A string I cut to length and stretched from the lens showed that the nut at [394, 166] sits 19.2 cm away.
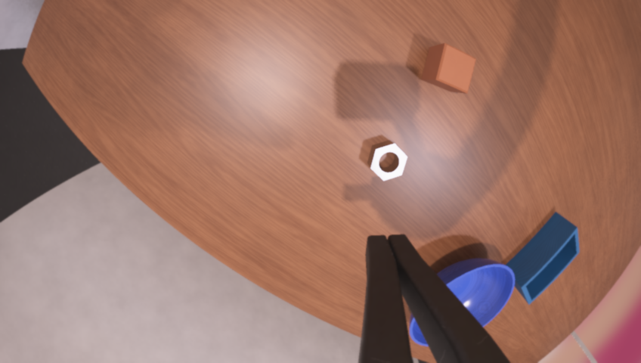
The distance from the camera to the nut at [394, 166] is 19.2 cm.
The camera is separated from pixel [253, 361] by 46.4 cm.
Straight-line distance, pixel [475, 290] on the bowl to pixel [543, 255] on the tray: 9.9 cm.
